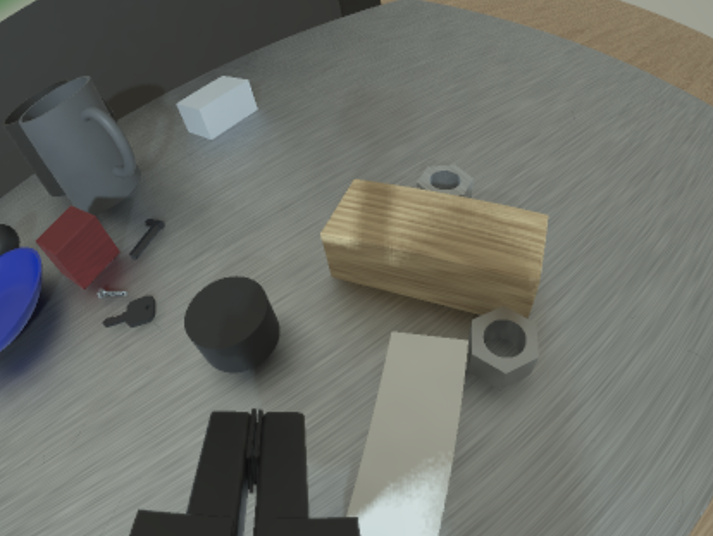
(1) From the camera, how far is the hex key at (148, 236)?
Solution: Close to 29.6 centimeters.
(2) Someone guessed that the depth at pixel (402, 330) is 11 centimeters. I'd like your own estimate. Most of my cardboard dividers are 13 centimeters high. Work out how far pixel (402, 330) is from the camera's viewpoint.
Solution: 22.4 centimeters from the camera.
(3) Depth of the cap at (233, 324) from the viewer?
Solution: It's 20.7 centimeters away.
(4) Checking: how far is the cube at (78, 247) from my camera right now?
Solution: About 26.2 centimeters from the camera.
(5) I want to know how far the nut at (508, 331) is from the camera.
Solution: Close to 20.6 centimeters.
